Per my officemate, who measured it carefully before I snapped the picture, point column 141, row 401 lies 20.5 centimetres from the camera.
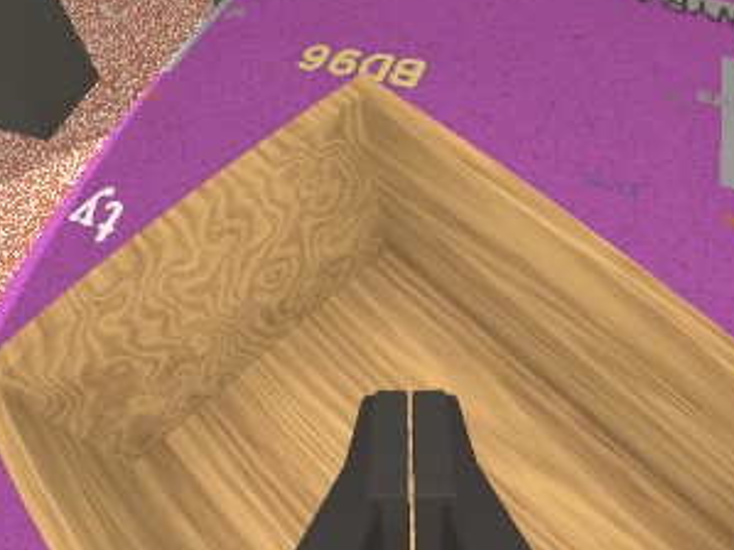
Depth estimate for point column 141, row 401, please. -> 20.5 centimetres
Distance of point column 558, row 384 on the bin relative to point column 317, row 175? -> 10.9 centimetres
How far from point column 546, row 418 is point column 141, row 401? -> 14.2 centimetres
